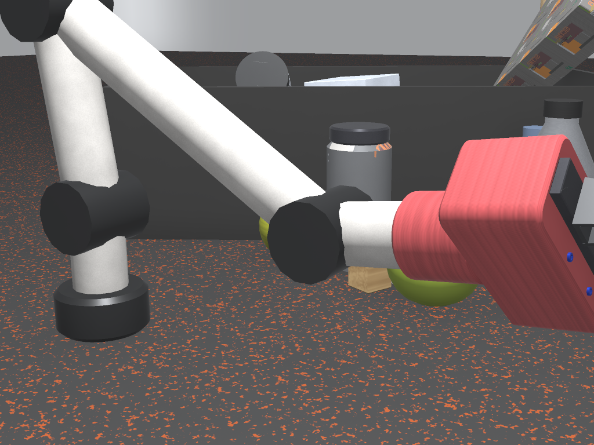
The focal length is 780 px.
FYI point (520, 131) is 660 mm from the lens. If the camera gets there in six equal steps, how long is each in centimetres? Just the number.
11
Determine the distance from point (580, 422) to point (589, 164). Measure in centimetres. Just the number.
18.2
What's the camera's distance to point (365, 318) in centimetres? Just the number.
50.8
